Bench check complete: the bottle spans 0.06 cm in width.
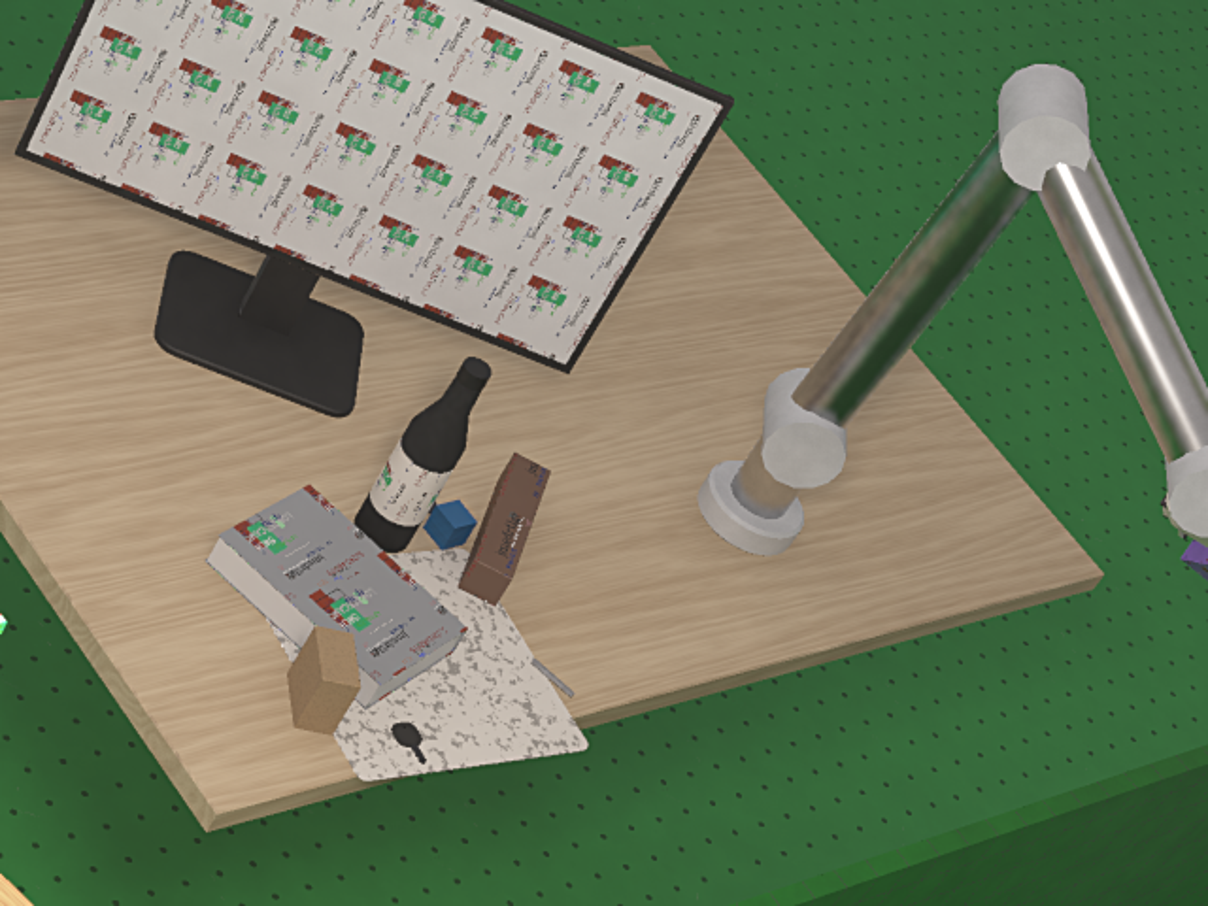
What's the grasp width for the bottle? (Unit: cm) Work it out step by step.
0.06 cm can't be right, so I'll go by the picture.
Depth ≈ 347.1 cm
Endpoints: (403, 437), (453, 467)
Size in the image = √((453 − 403)² + (467 − 437)²) = 58 px
Focal length ≈ 3570 px
Physical size = depth × size in the image ÷ focal length = 347.1 × 58 ÷ 3570 = 5.6 cm
